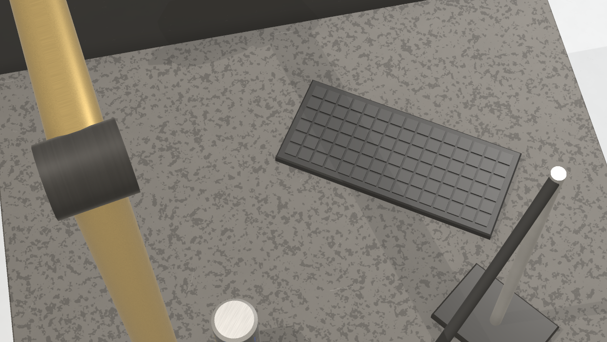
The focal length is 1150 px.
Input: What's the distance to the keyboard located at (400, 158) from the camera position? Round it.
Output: Around 152 centimetres.
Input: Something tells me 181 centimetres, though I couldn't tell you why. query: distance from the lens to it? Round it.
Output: Around 152 centimetres.
